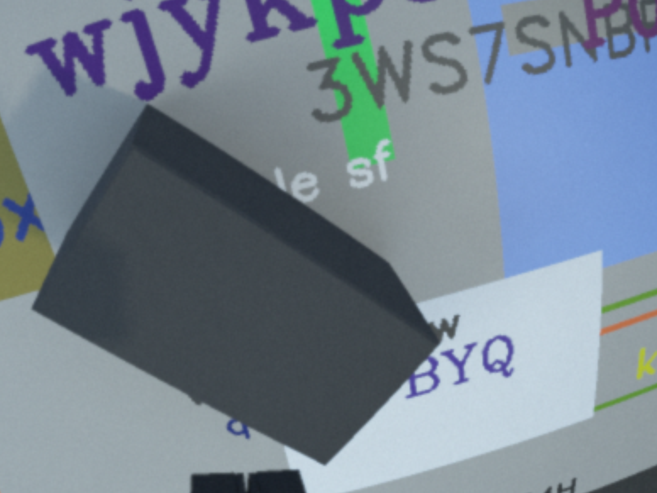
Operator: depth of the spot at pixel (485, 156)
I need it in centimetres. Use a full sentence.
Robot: The distance between the lens and the spot at pixel (485, 156) is 19.4 centimeters.
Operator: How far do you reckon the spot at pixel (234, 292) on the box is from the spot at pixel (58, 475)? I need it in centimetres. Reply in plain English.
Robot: Straight-line distance, the spot at pixel (234, 292) on the box to the spot at pixel (58, 475): 12.7 centimeters.
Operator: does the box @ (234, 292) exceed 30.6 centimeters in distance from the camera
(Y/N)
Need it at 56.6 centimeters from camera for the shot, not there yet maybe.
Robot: N
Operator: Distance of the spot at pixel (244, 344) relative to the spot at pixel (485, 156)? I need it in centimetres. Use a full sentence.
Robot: Measured point to point, the spot at pixel (485, 156) and the spot at pixel (244, 344) are 9.7 centimeters apart.
